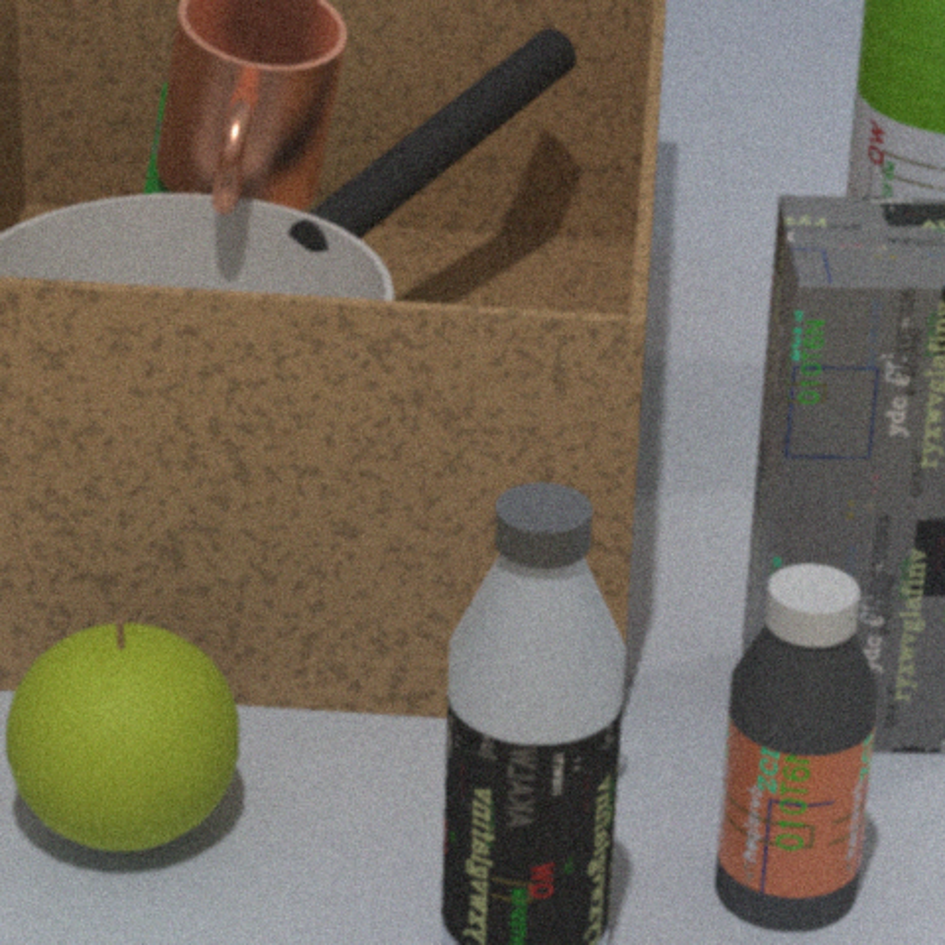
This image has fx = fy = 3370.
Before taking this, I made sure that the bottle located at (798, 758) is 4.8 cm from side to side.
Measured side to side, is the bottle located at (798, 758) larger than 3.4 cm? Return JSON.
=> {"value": true}
